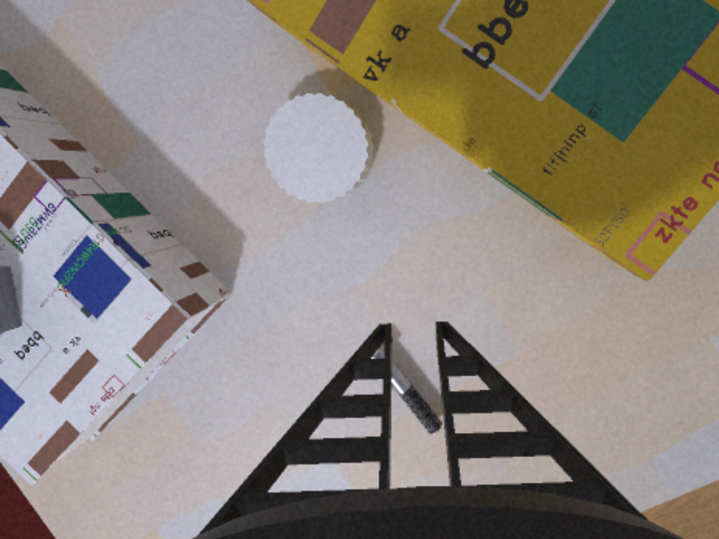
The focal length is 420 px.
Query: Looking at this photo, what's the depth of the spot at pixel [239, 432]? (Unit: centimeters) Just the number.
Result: 22.8
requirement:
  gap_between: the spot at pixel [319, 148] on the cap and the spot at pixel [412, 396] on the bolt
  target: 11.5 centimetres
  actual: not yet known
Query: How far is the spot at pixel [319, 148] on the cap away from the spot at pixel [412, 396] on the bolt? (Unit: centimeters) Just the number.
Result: 11.6
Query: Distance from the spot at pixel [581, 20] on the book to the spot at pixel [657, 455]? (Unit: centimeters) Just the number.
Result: 18.6
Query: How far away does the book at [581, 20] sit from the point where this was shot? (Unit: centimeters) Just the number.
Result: 12.8
